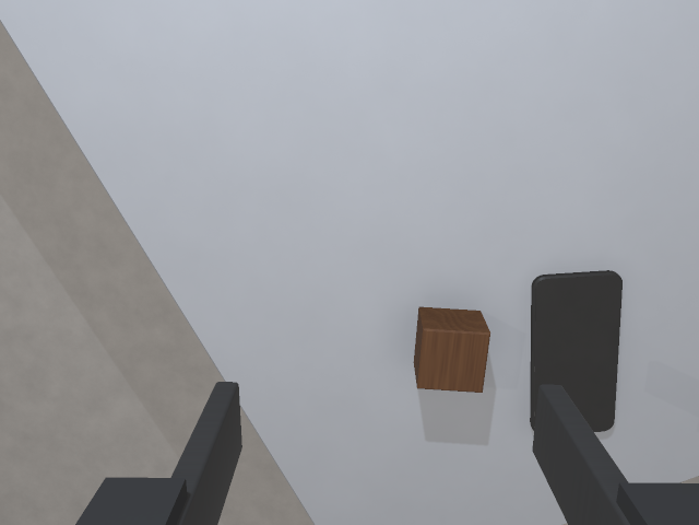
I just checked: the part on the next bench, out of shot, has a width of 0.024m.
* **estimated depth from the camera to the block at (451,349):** 0.447m.
